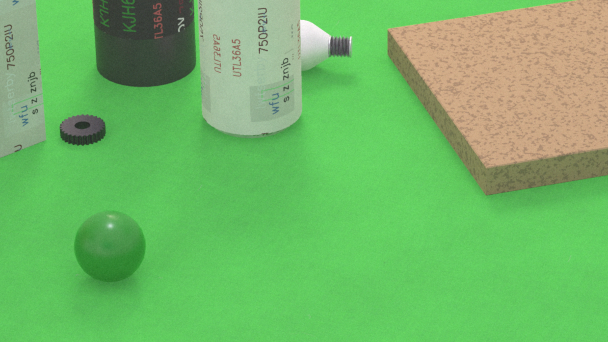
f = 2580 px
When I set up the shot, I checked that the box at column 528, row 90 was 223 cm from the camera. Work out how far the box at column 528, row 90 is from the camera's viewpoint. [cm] 223 cm
